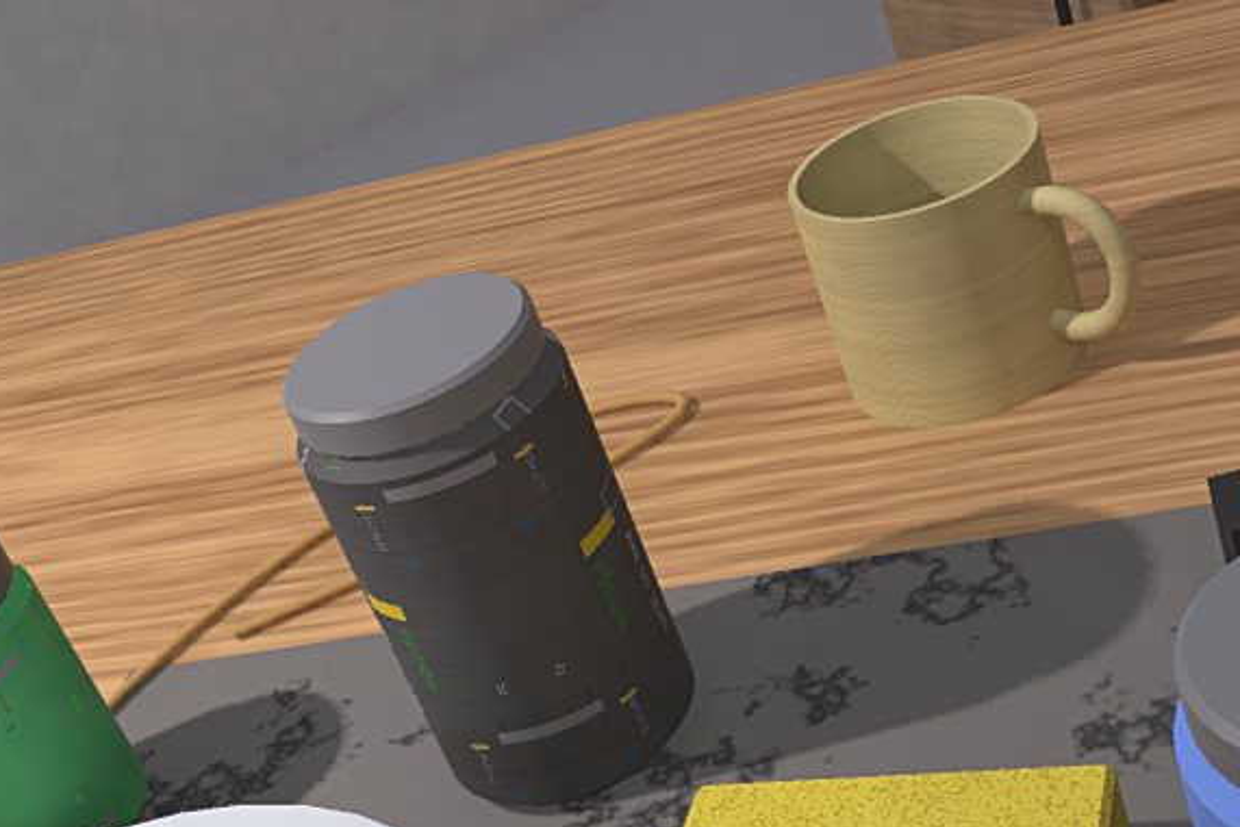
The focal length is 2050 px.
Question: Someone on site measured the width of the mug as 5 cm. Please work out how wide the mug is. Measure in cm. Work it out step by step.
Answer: Physical span: about 5.0 cm (as stated)
There's nothing to calculate: the width is 5.0 cm.
